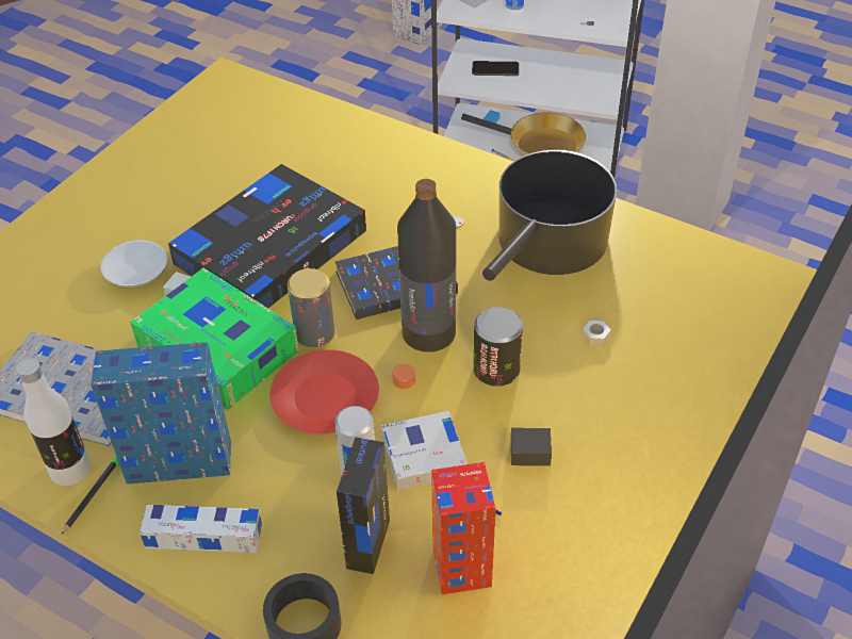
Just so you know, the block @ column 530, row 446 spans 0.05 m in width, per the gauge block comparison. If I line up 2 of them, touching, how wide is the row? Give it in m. Going by the figure you gave, it's 0.1 m.
